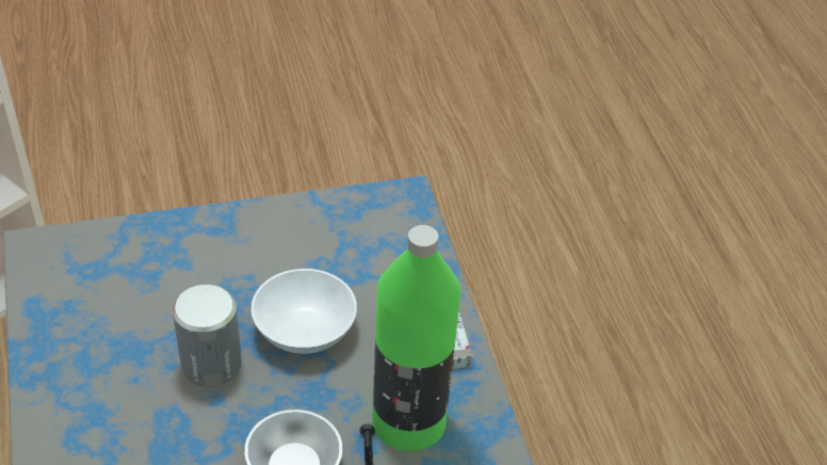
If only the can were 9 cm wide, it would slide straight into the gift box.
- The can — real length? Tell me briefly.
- 12 cm end to end.
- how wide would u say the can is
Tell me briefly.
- roughly 7 cm
